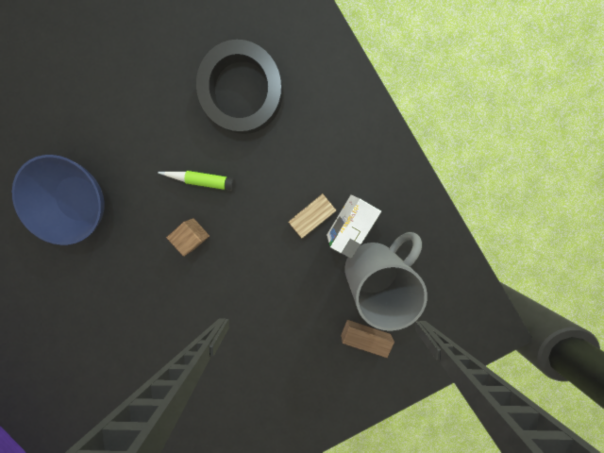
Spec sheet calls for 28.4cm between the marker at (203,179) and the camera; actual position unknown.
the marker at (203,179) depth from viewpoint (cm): 38.2
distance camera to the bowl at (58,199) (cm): 40.7
